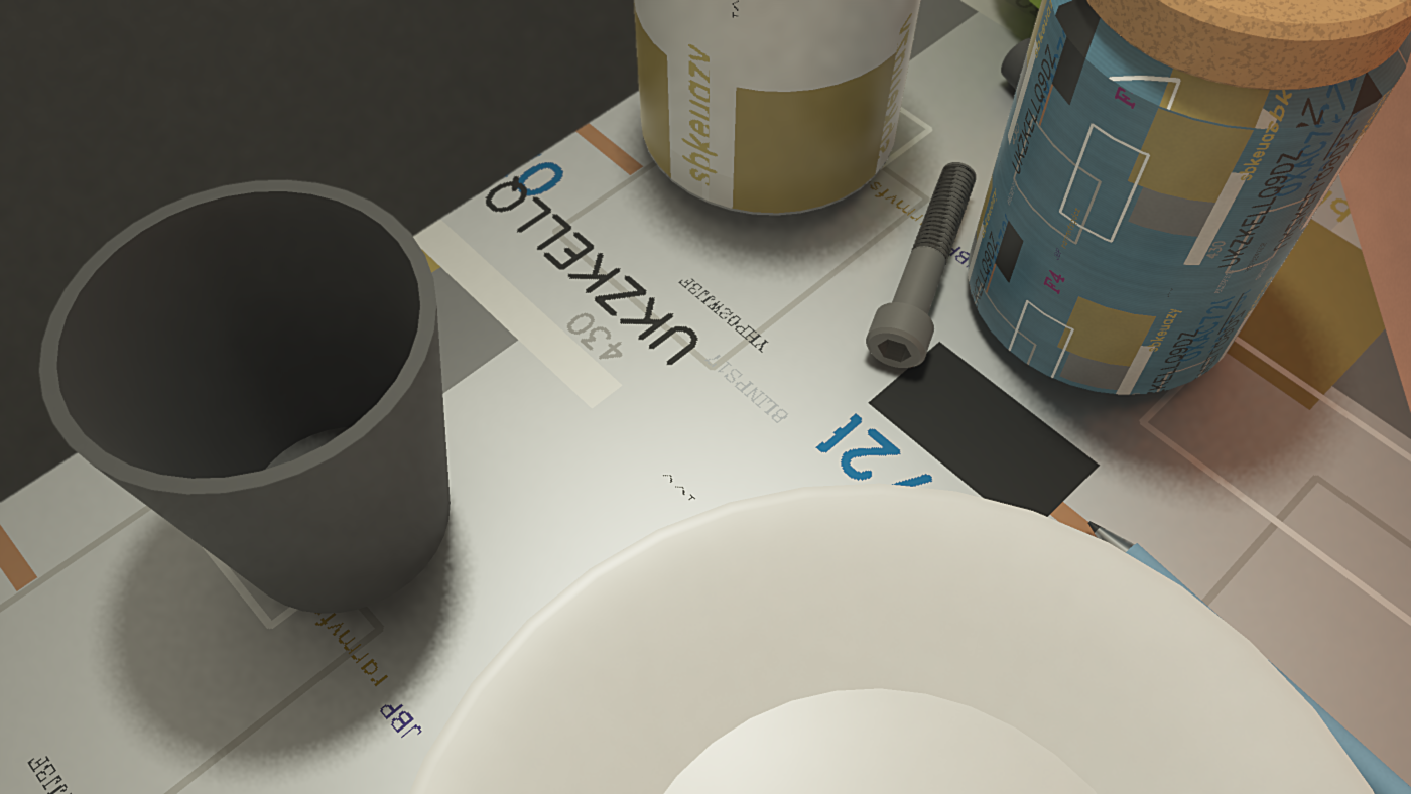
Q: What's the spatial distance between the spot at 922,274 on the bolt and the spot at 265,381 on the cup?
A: 16.2cm.
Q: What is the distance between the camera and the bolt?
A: 31cm.
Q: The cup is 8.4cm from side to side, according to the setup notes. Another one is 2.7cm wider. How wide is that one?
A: 11.1cm.
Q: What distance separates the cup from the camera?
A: 27.4cm.
